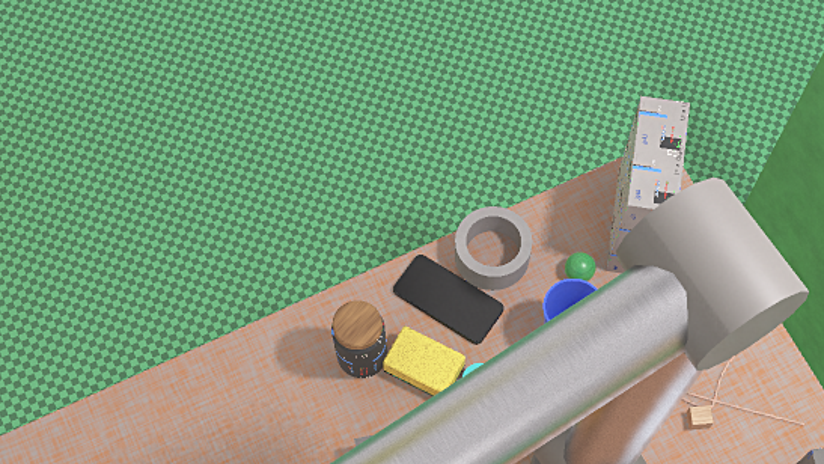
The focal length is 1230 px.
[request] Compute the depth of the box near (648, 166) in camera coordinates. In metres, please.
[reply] Close to 1.54 m.
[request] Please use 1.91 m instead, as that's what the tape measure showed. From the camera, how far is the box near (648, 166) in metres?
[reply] It's 1.91 m.
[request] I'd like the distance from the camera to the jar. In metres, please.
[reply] It's 1.92 m away.
